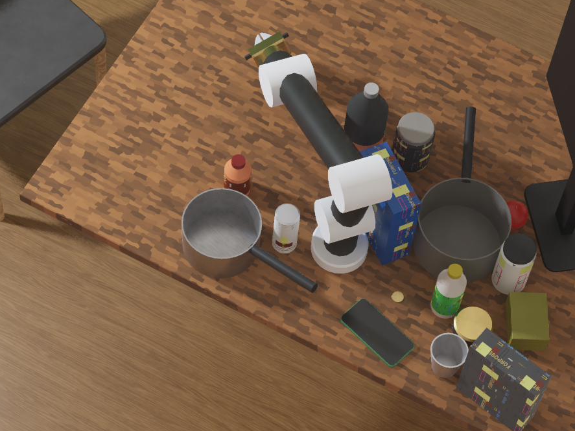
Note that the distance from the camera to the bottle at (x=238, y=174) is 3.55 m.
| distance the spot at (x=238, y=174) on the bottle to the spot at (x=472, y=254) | 0.5 m |
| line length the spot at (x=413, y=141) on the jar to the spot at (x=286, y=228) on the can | 0.32 m |
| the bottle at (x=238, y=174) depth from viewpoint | 3.55 m |
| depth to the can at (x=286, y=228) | 3.48 m |
